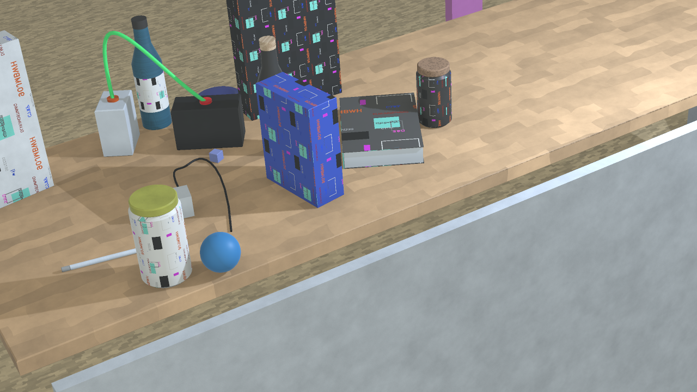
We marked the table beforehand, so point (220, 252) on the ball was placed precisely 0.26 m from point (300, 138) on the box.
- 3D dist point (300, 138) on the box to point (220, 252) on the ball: 0.26 m
